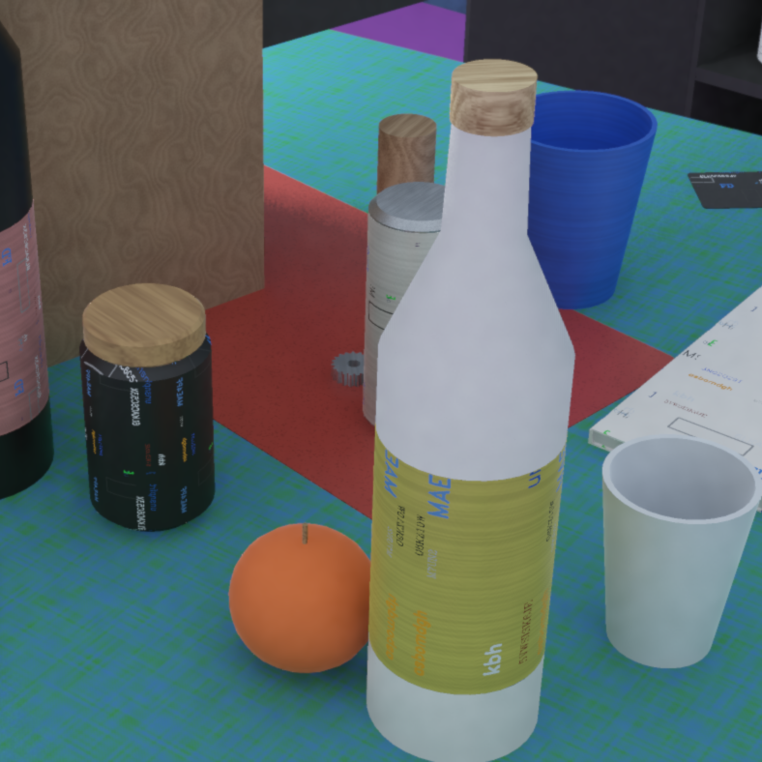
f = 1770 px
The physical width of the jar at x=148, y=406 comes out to 2.5 in.
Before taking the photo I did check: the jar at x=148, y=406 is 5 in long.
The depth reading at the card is 47.8 in.
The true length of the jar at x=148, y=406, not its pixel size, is 5 in.
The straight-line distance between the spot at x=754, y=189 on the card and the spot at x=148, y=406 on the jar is 22.1 in.
